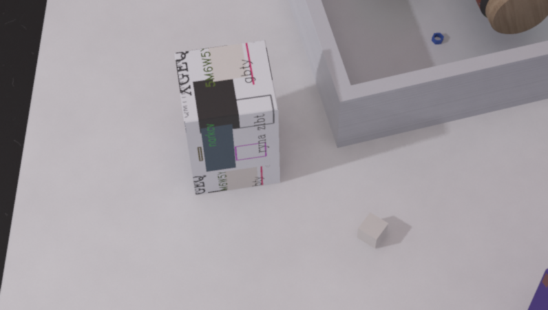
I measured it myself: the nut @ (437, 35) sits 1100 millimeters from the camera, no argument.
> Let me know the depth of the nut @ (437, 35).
1100 millimeters
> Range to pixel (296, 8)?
1093 millimeters
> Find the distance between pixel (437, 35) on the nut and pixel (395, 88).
135 millimeters
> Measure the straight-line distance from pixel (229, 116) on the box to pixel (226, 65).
47 millimeters
